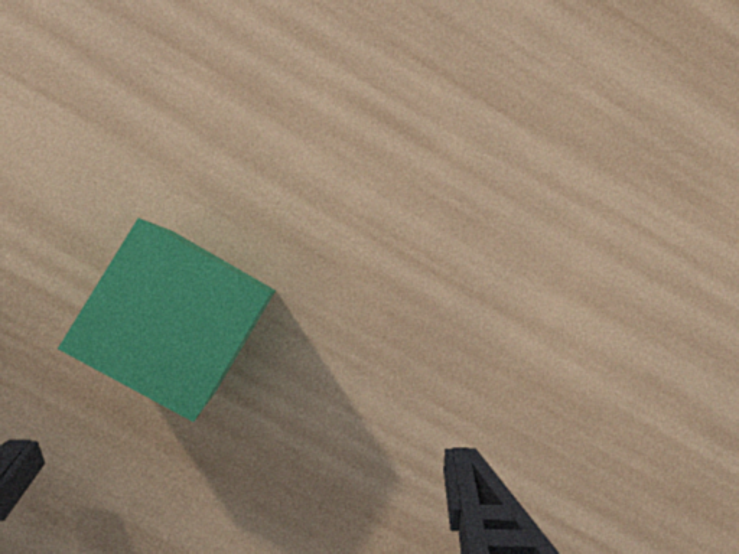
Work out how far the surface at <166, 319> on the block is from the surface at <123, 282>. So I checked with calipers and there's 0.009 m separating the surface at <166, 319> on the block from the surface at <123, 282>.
0.009 m
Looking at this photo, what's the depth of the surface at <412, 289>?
0.121 m
